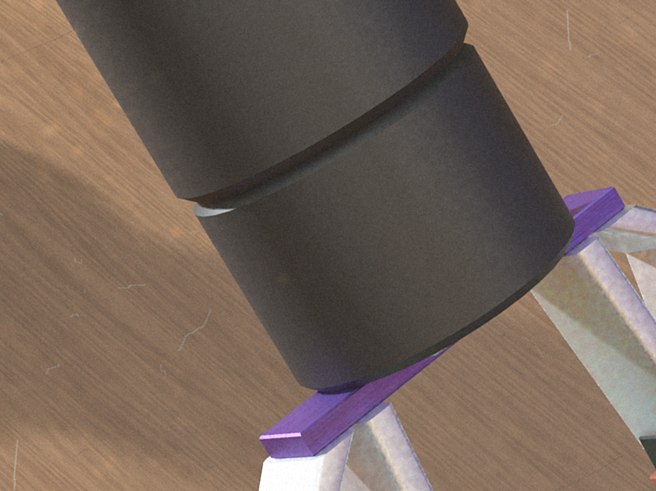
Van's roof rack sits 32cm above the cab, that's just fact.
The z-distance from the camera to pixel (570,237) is 61.6cm.
